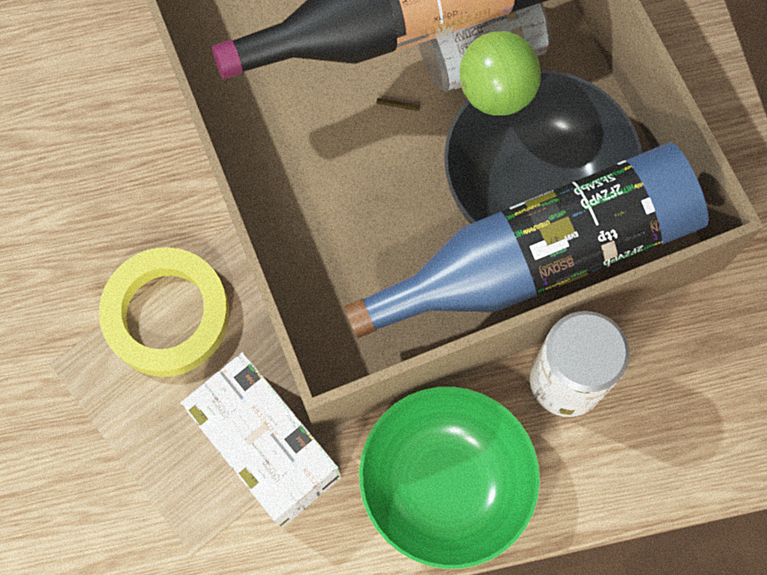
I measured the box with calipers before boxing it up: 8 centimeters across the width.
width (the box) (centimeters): 8
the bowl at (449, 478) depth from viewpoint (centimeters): 123.9
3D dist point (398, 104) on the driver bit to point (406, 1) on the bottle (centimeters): 18.2
